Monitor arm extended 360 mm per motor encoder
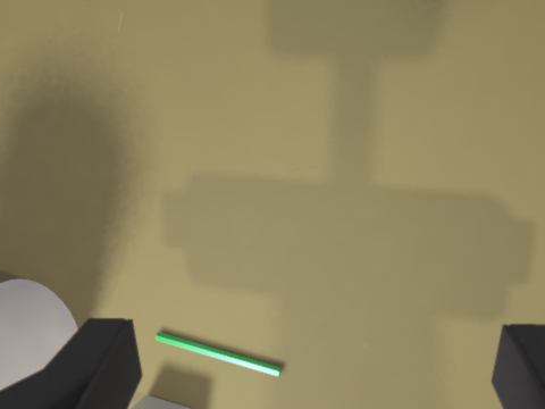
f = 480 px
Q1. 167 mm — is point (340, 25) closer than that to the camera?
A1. no

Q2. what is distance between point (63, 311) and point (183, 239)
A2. 84 mm

